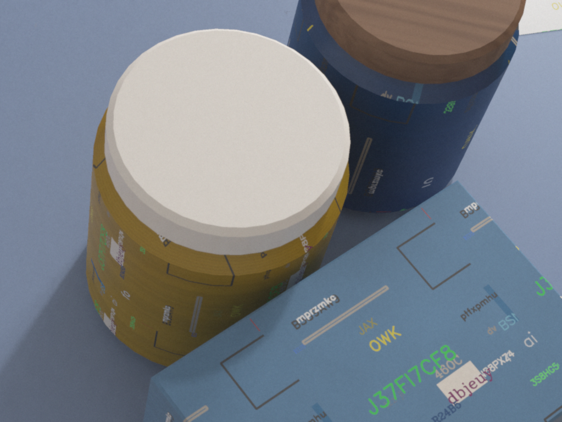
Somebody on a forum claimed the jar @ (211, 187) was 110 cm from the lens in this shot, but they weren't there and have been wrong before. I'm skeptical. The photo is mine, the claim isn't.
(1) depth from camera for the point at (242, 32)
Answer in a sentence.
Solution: The point at (242, 32) is at a depth of 43.8 cm.
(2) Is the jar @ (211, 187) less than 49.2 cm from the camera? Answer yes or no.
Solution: yes
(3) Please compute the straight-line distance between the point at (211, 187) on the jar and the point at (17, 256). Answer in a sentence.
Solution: The 3D distance between the point at (211, 187) on the jar and the point at (17, 256) comes to 11.7 cm.
